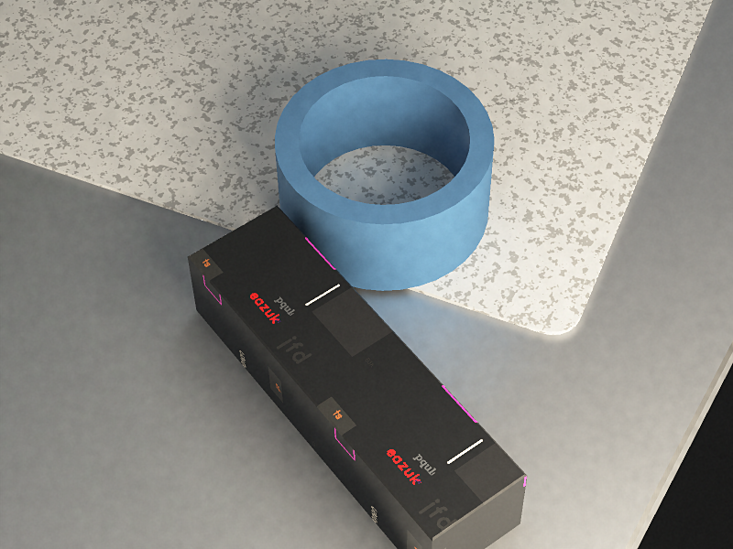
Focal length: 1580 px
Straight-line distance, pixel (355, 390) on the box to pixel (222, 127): 19.2 centimeters.
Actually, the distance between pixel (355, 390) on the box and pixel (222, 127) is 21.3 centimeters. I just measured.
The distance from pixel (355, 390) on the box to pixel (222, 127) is 21.3 centimeters.
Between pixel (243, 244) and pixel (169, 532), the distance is 14 centimeters.
